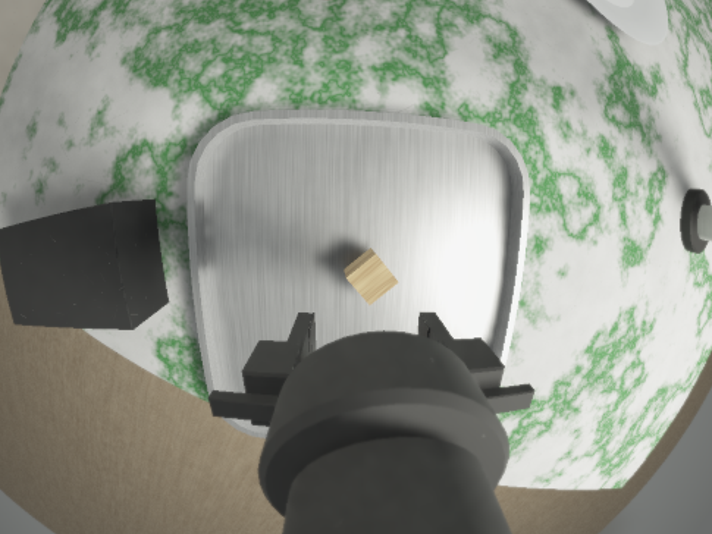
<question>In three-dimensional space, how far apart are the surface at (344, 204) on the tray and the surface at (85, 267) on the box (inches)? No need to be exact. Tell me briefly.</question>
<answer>That's roughly 7 in.</answer>
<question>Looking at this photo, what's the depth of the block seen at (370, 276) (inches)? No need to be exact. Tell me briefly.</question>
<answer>Roughly 8 in.</answer>
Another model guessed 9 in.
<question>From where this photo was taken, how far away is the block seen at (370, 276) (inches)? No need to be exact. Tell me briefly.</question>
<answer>Estimated at 8 in.</answer>
